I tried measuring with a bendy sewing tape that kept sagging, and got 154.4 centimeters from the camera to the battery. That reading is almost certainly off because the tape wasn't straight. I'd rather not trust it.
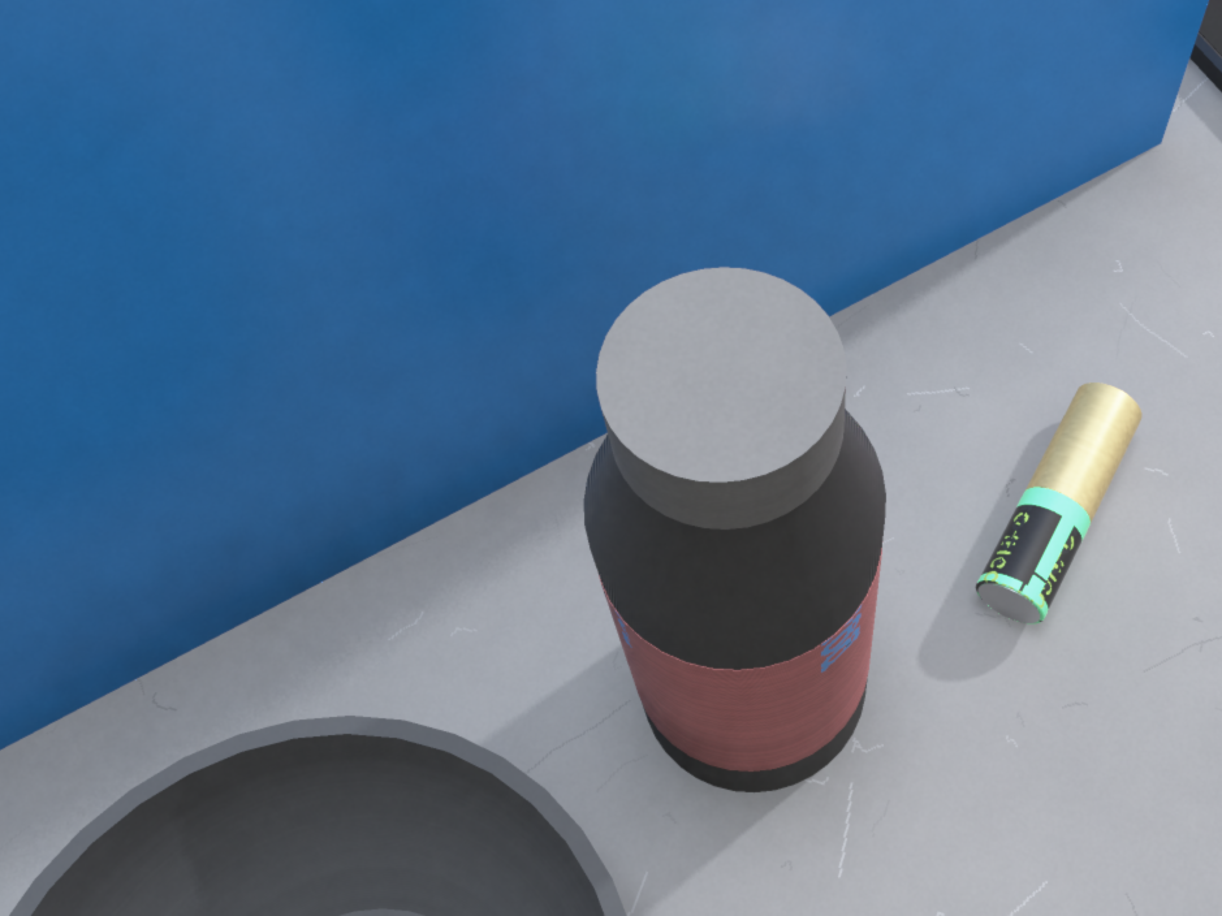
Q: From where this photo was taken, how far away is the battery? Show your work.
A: True size ≈ 1.4 cm
Edge pixels: (1028, 486), (1093, 518)
Size in the image = √((1093 - 1028)² + (518 - 486)²) = 72 px
Focal length ≈ 1410 px
Depth = focal length · true size / size in the image = 1410 · 1.4 / 72 = 27.4 cm
